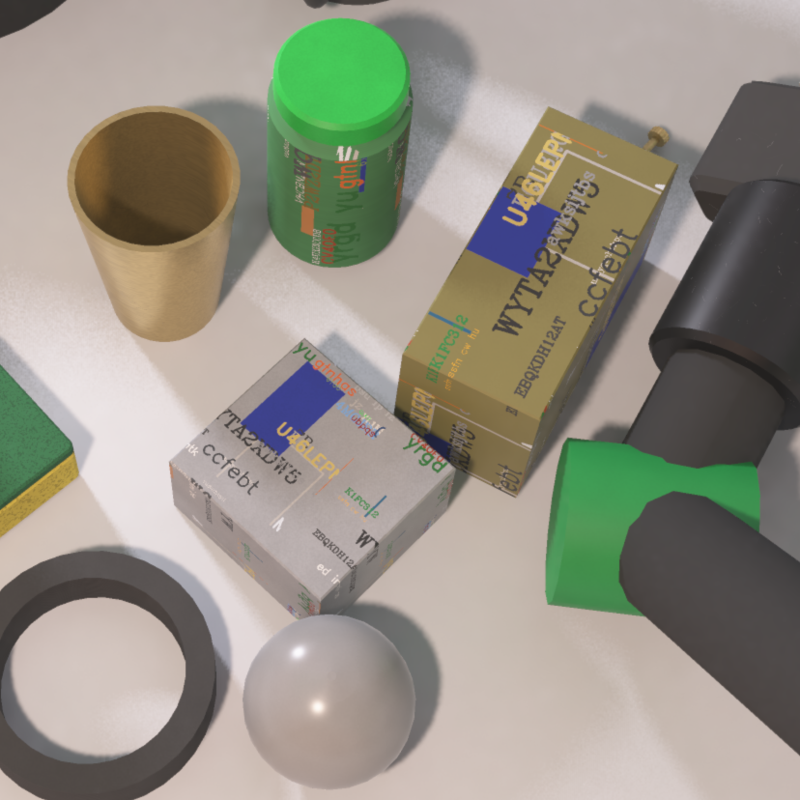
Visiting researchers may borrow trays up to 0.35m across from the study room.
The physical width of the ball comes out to 0.065m.
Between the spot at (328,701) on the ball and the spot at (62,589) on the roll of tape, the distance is 0.132m.
